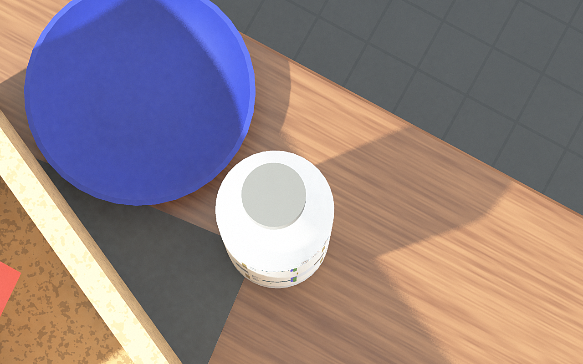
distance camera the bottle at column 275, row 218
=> About 32.9 inches.
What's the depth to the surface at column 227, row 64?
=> About 40.2 inches.
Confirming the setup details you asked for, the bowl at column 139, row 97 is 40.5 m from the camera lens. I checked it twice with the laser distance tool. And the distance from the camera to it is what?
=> 40.5 m can't be right. It looks like about 40.5 inches.
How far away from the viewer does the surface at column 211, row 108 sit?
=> About 40.4 inches.
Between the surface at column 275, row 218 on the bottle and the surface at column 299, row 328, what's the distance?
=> About 7.6 inches.
